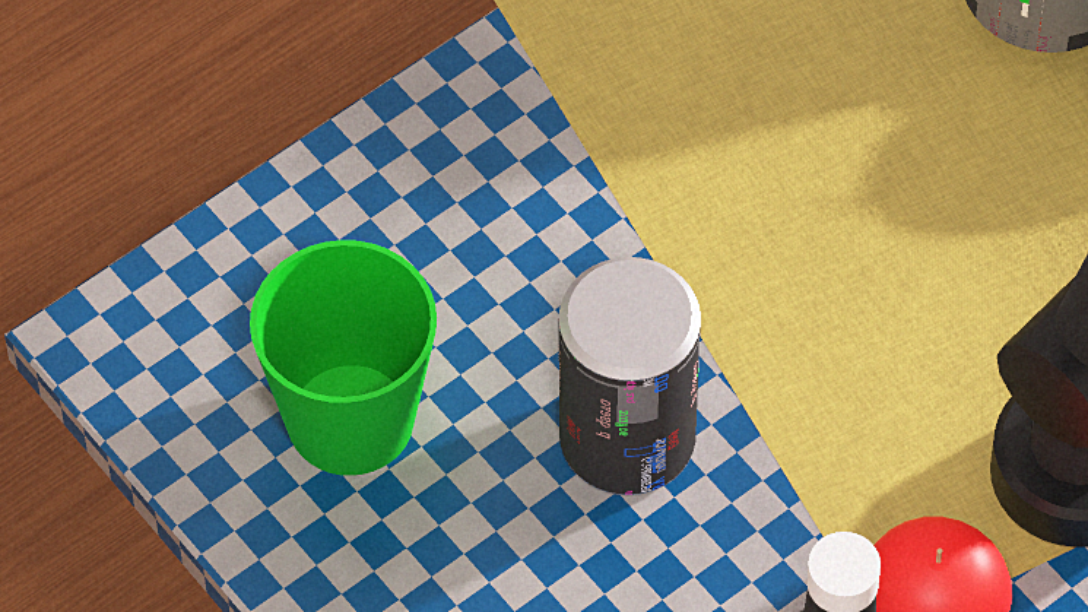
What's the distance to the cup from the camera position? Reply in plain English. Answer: Its depth is about 2.62 m.
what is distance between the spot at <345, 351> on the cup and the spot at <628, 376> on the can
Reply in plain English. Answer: ~0.19 m
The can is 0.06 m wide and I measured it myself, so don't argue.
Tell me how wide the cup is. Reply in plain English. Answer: 0.08 m wide.
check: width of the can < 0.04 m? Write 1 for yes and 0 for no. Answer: 0
